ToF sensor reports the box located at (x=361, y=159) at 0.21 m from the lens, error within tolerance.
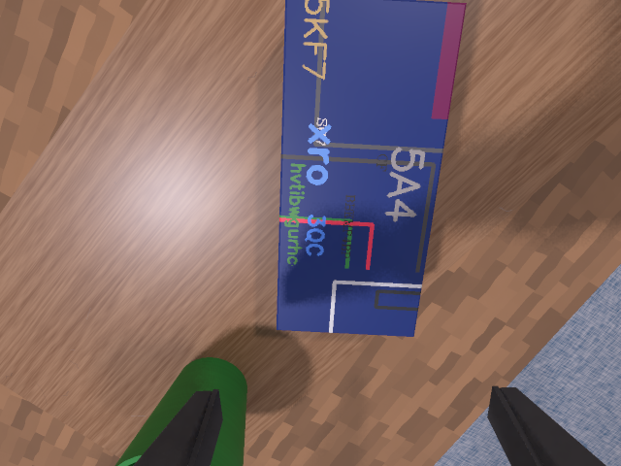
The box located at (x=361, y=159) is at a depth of 0.21 m.
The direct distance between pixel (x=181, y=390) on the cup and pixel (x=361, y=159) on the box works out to 0.207 m.
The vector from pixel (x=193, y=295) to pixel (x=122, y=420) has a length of 0.144 m.
